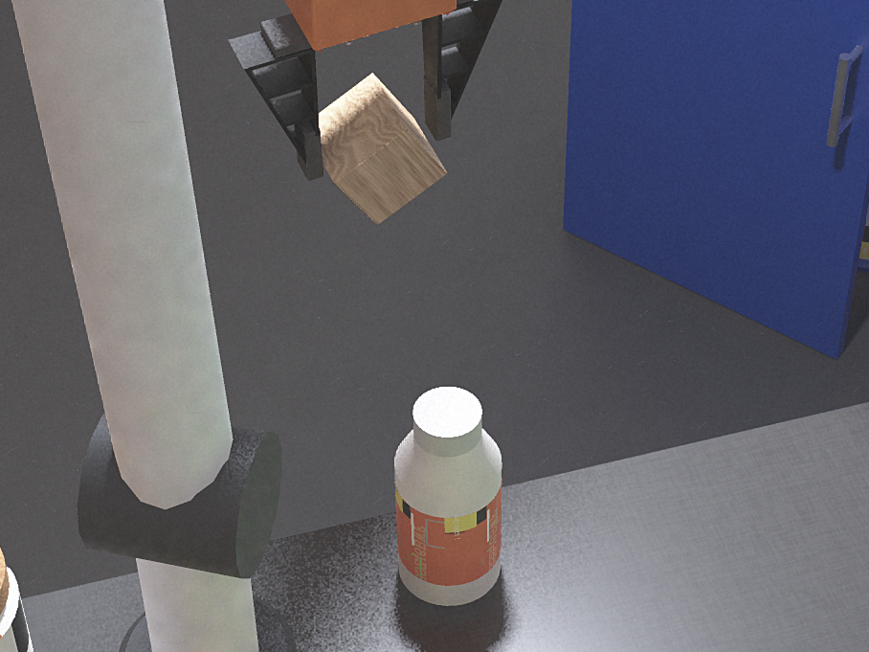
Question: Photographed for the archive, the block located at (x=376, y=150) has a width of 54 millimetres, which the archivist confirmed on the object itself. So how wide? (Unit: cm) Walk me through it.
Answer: Actual size = 5.4 cm, as given
There's nothing to calculate: the width is 5.4 cm.
